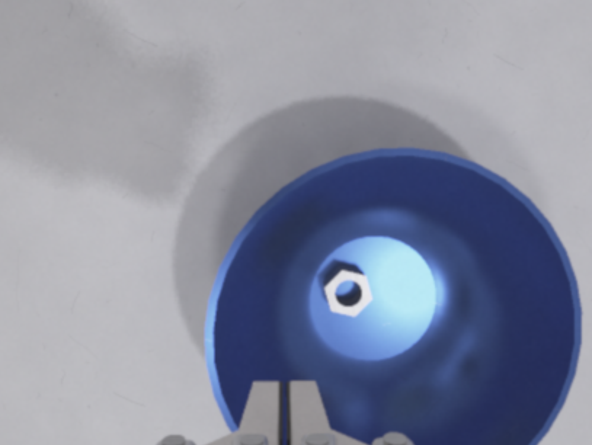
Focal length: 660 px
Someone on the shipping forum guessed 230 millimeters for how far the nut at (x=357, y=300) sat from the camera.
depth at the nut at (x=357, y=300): 303 millimeters.
